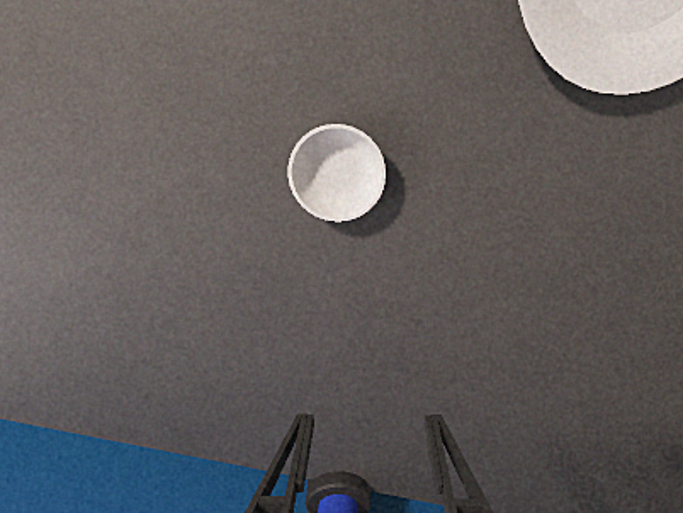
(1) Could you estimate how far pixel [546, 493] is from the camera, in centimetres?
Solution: 52 cm
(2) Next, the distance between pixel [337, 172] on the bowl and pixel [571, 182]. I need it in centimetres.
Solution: 21 cm
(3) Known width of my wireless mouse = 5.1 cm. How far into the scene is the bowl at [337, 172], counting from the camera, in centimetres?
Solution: 33 cm
